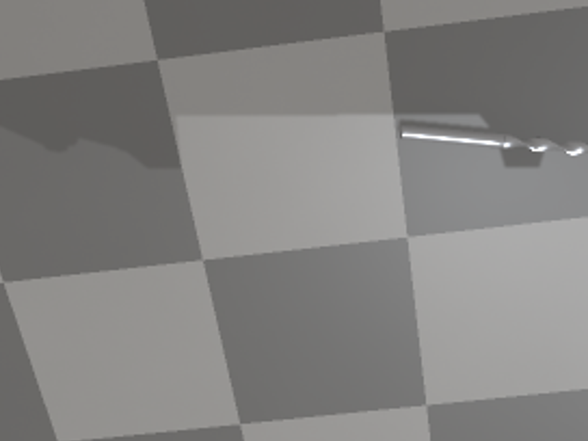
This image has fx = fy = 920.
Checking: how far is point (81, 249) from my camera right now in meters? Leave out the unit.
0.216

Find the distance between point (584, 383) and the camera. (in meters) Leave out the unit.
0.224

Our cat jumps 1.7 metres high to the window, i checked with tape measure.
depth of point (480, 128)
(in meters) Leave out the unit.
0.197

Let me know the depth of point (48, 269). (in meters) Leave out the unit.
0.219

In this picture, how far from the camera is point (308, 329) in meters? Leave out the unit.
0.222

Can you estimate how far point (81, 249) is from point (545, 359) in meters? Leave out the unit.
0.114

